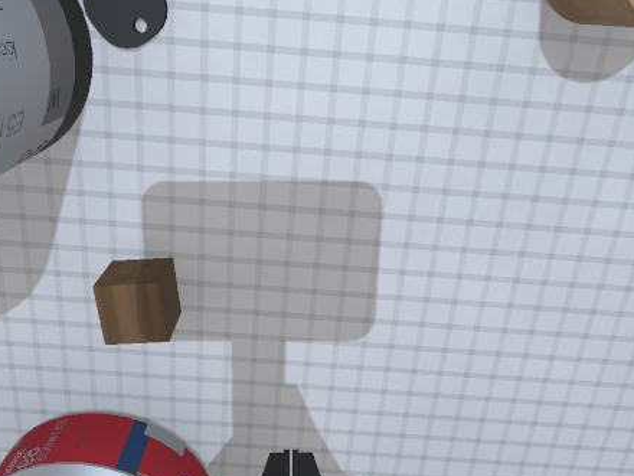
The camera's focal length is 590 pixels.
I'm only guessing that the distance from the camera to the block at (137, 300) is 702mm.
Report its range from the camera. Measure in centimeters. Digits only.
18.1
